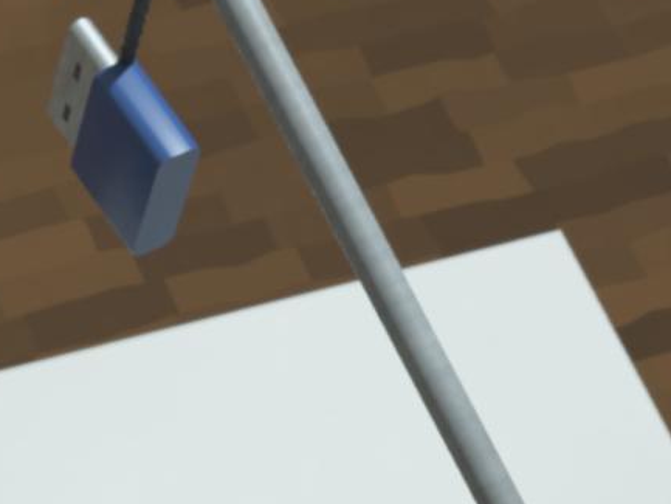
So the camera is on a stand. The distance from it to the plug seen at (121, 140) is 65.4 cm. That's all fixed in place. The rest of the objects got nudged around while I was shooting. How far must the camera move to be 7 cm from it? That comes to 58.4 cm.
